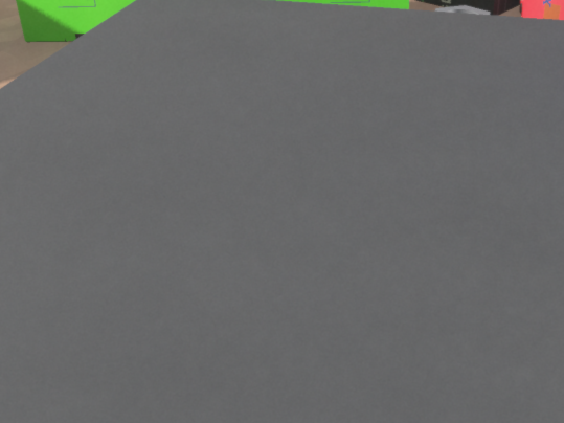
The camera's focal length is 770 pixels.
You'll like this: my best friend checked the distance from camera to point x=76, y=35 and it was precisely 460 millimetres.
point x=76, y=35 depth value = 460 millimetres
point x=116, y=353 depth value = 186 millimetres
